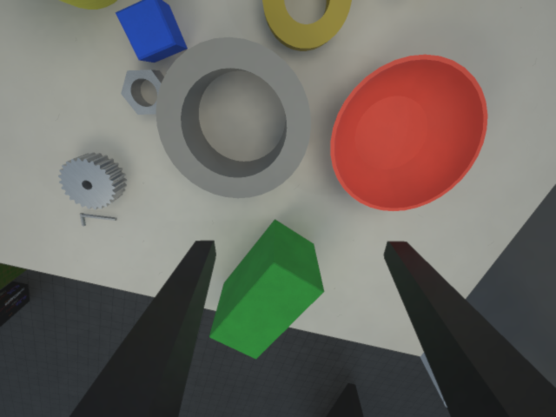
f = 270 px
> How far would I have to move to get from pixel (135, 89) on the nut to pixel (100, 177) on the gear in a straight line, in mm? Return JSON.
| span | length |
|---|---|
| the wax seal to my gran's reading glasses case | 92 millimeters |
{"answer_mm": 82}
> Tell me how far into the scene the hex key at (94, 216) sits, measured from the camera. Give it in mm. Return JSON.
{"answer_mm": 276}
